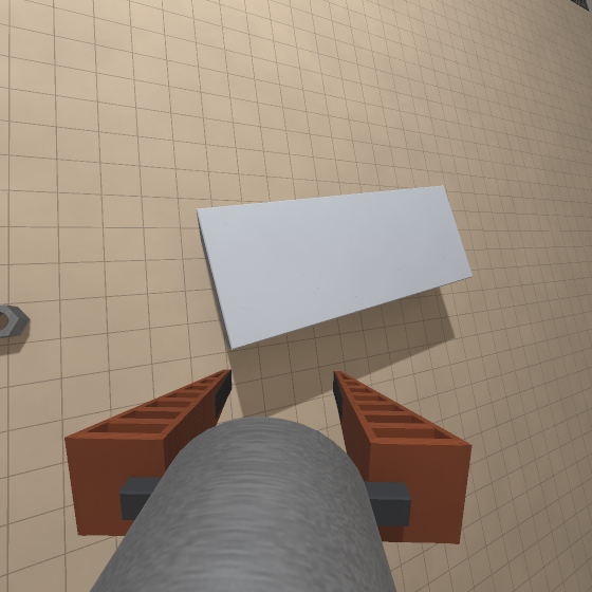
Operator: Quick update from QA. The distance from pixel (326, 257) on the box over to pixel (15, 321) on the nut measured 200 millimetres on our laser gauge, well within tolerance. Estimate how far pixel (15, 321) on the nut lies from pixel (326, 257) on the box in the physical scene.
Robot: Using the given value, 200 millimetres.
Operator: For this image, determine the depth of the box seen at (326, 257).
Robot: The camera is 173 millimetres from the box seen at (326, 257).
